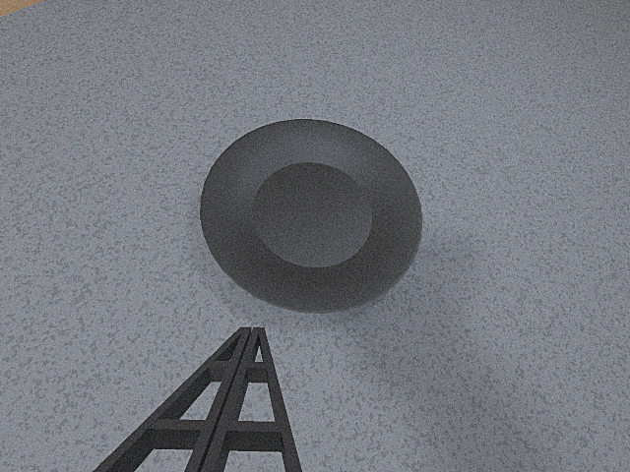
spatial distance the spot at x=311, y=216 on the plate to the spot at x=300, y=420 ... 190 mm
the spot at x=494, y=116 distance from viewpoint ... 424 mm
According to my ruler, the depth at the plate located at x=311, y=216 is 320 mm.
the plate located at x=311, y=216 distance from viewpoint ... 320 mm
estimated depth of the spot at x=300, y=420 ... 242 mm
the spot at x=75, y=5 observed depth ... 428 mm
